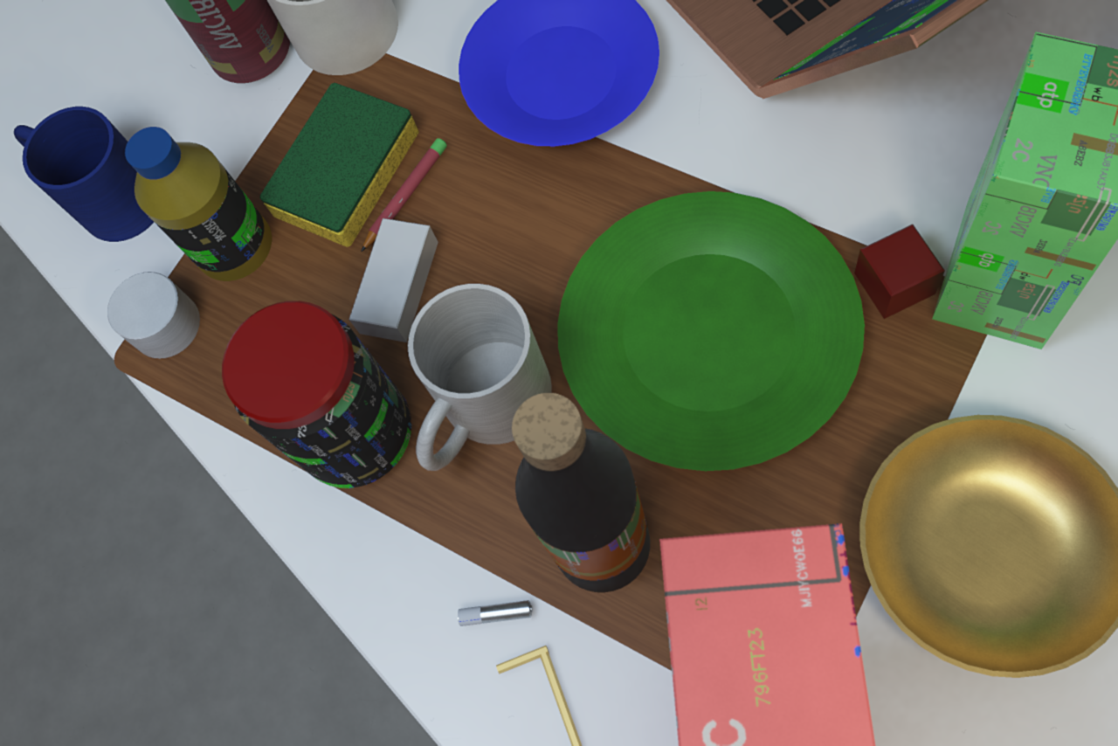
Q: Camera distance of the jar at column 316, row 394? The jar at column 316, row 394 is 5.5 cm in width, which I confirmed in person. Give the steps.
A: True span = 5.5 cm (your figure)
Edges: (276, 446), (360, 341)
Span in the image = sqrt((360 - 276)**2 + (446 - 341)**2) = 134 px
Focal length ~ 1120 px
Depth = focal length * true span / span in the image = 1120 * 5.5 / 134 = 46.0 cm
